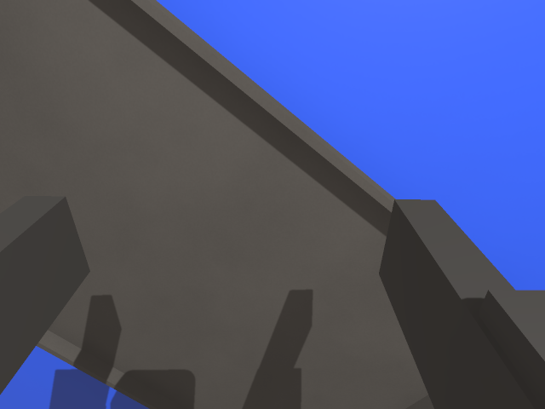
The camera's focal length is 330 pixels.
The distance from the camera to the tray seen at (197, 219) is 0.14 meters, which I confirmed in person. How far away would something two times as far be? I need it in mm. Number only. 280
